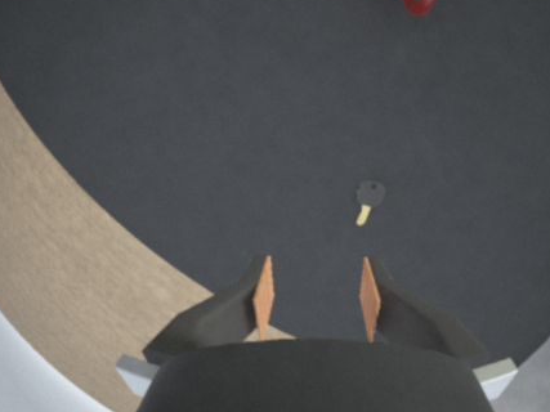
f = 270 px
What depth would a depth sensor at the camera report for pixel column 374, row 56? 185 millimetres
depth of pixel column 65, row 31 207 millimetres
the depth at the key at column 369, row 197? 225 millimetres
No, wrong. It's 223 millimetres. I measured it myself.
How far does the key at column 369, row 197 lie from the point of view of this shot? 223 millimetres
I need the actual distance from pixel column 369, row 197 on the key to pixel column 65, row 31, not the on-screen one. 377 millimetres
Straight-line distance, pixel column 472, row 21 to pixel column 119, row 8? 339 millimetres
